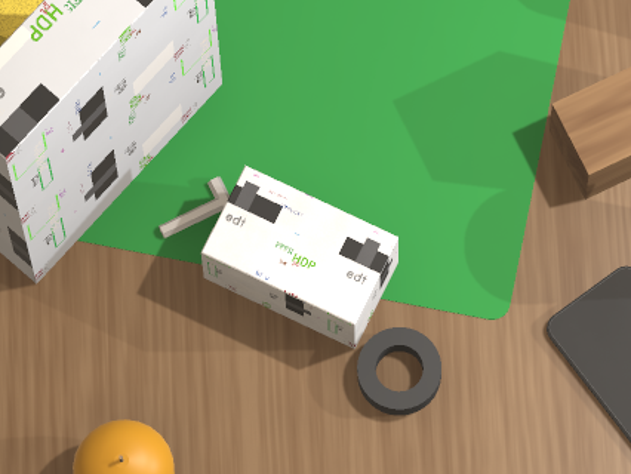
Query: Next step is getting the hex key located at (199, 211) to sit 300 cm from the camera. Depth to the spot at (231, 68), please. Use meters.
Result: I'd say 3.69 meters.
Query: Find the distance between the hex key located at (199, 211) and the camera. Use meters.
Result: Its depth is about 3.66 meters.
